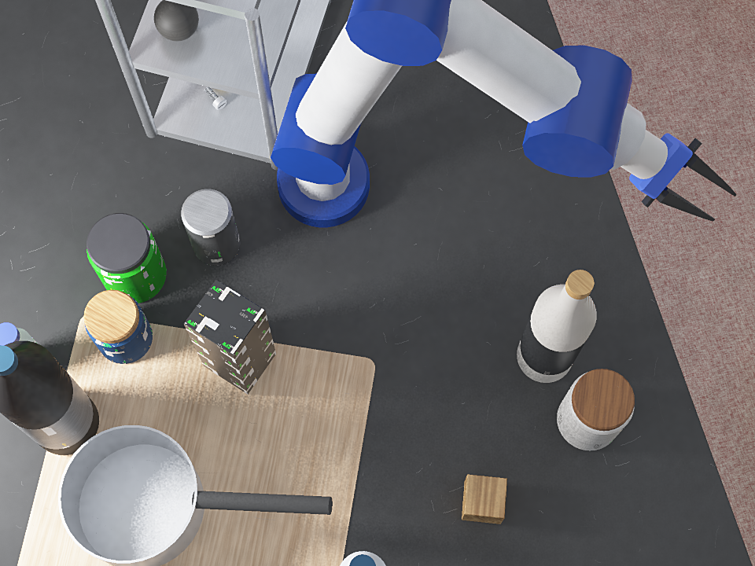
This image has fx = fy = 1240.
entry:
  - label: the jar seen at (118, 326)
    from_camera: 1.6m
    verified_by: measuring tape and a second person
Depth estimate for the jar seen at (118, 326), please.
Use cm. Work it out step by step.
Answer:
Depth ≈ 160.0 cm (given)
So the depth is 160.0 cm.
